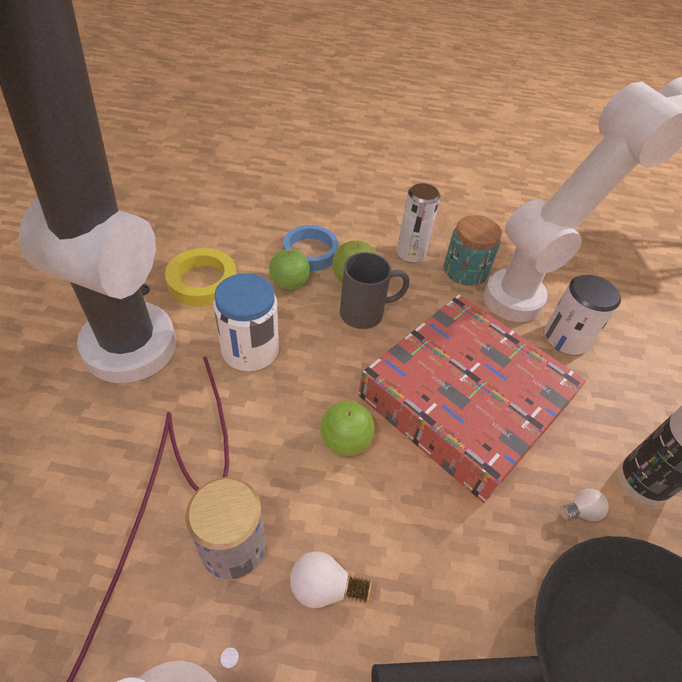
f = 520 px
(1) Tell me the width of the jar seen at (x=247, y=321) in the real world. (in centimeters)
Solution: 8.1
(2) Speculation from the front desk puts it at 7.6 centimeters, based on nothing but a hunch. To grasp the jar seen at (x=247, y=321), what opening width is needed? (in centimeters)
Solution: 8.1
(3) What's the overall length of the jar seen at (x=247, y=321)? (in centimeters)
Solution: 13.9
